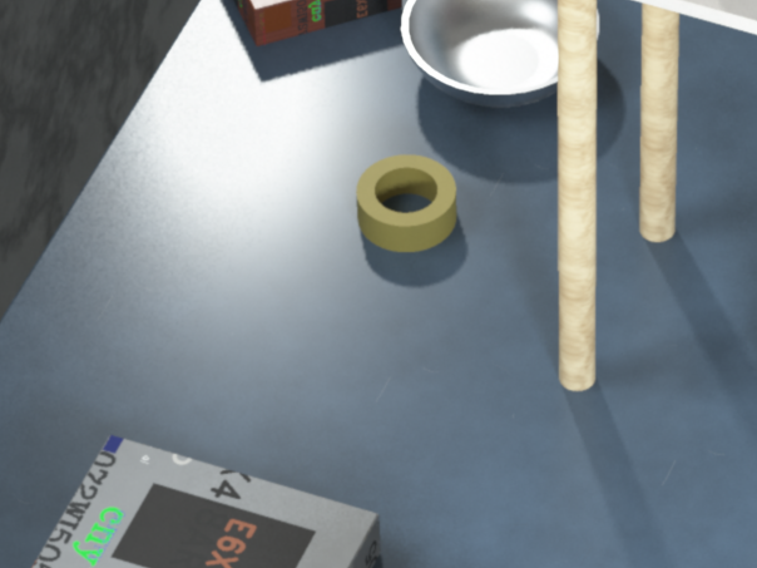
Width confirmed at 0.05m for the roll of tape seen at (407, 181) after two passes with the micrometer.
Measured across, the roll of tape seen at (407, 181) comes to 0.05m.
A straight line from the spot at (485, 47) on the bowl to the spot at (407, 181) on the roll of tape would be 0.11m long.
